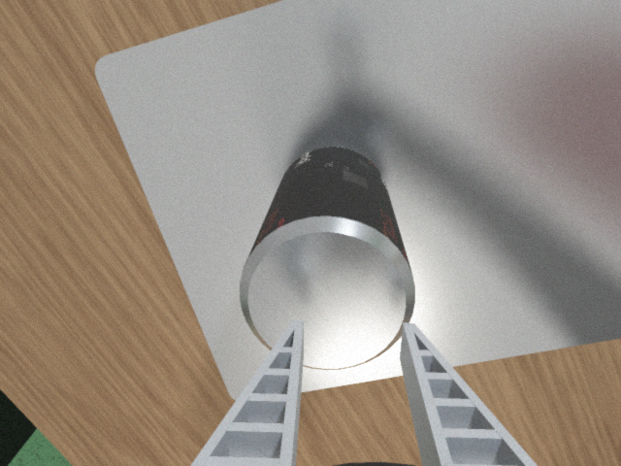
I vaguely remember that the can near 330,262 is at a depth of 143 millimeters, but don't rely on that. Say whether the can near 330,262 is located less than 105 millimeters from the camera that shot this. nope
